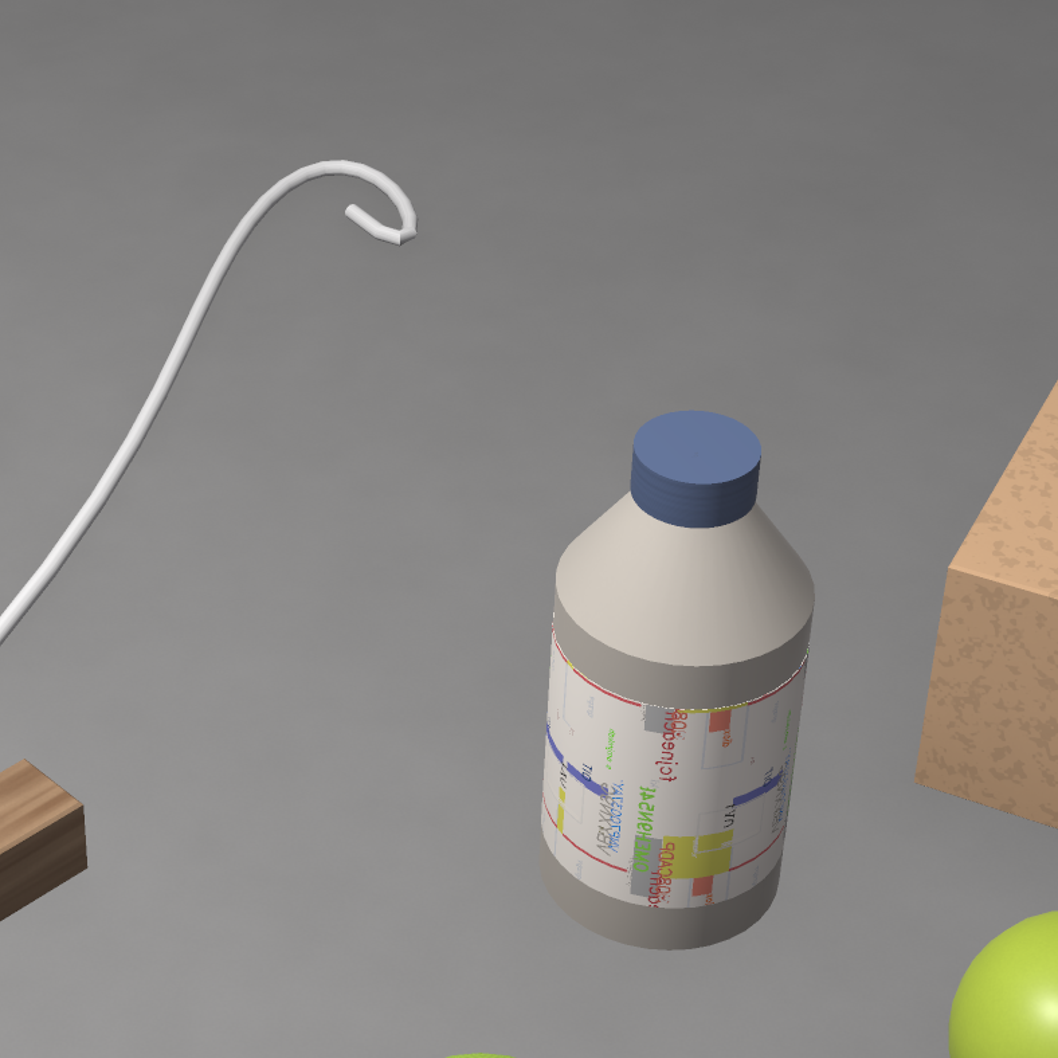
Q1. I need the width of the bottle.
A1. 6.1 centimetres

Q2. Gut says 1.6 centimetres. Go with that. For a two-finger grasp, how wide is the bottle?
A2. 6.1 centimetres

